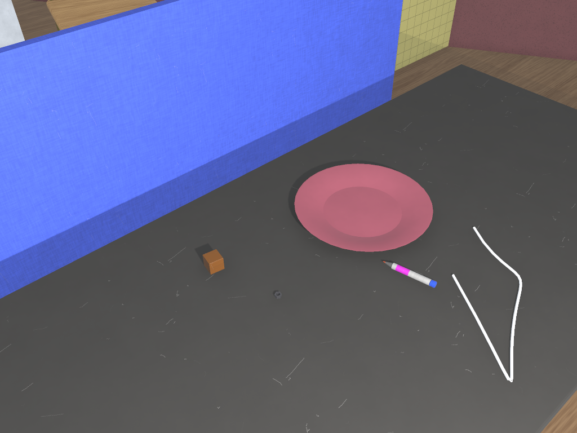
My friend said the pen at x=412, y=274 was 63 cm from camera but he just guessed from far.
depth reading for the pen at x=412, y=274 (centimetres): 87.4
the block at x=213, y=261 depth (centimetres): 87.9
